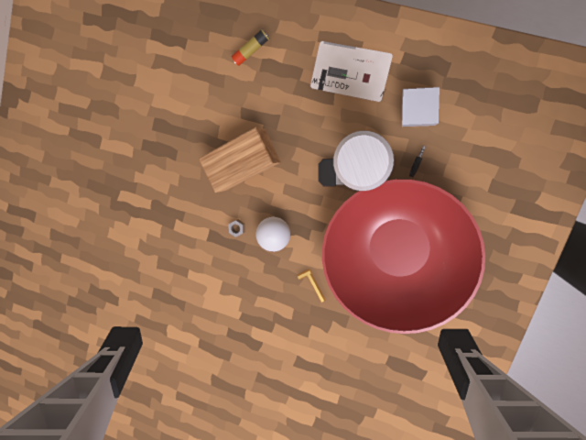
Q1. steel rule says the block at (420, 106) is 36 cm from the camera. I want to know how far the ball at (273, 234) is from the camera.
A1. 40.4 cm

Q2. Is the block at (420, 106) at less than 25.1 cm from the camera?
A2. No

